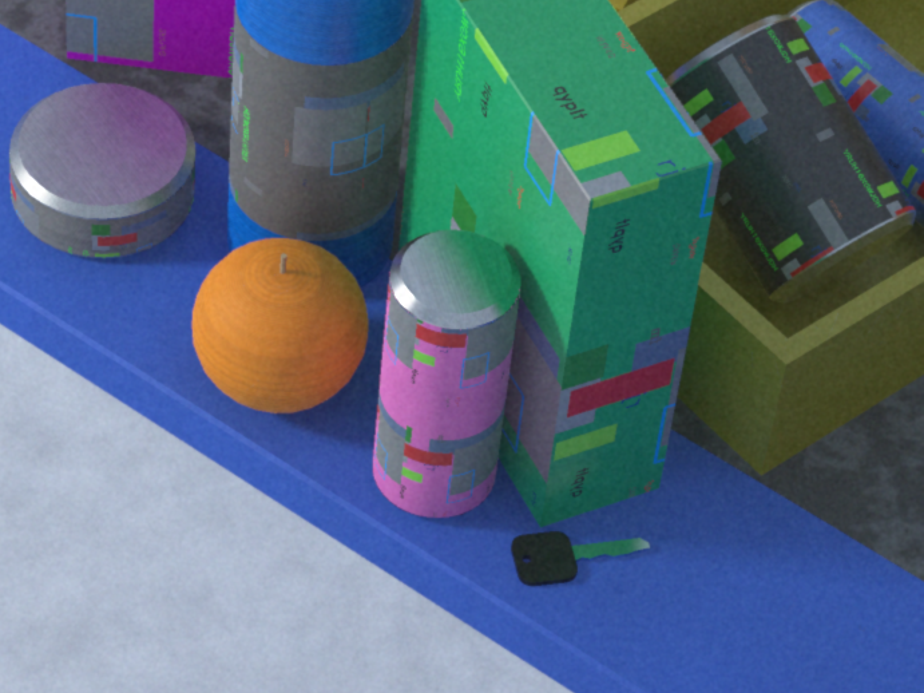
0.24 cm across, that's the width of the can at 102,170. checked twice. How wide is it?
0.24 cm can't be right. It looks like about 8 cm.
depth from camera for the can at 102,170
Around 160 cm
